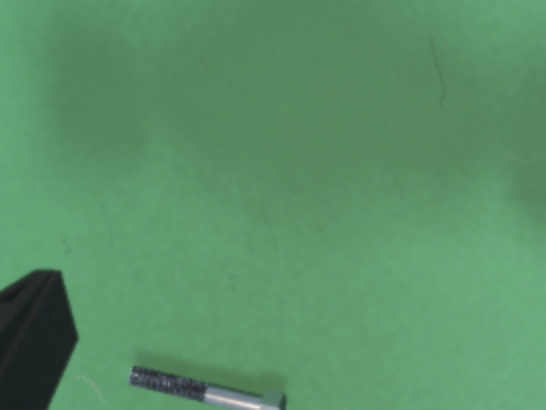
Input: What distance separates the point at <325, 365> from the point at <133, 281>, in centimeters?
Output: 5.3 centimetres
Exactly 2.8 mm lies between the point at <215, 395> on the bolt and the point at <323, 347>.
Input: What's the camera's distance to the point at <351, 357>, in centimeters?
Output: 15.1 centimetres
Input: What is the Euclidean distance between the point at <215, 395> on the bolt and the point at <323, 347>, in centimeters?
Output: 2.8 mm can't be right. It looks like about 2.8 centimetres.
